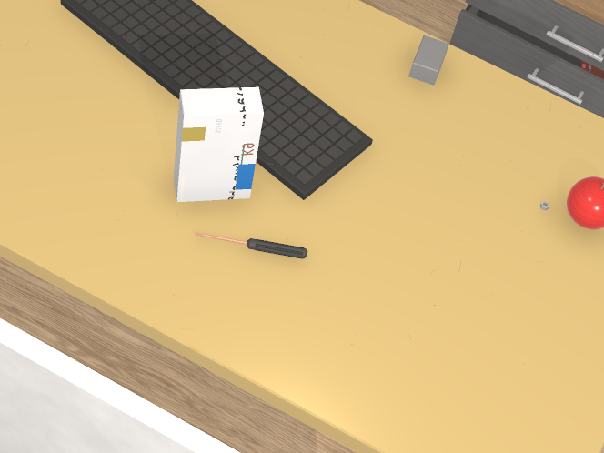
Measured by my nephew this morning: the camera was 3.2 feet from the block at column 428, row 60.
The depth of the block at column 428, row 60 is 3.2 feet.
